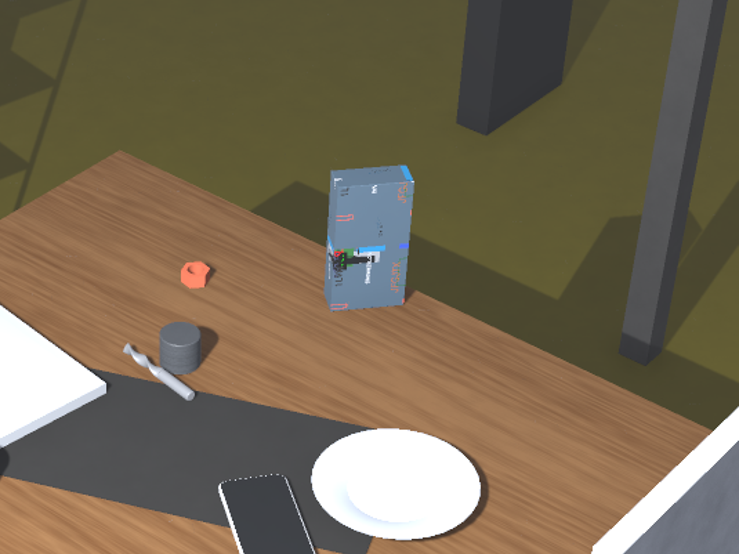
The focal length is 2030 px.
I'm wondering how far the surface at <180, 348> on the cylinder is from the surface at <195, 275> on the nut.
0.18 m
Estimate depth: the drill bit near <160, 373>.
2.37 m
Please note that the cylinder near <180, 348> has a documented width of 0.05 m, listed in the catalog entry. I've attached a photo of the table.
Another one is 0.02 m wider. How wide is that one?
0.07 m
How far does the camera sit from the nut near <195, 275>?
2.7 m
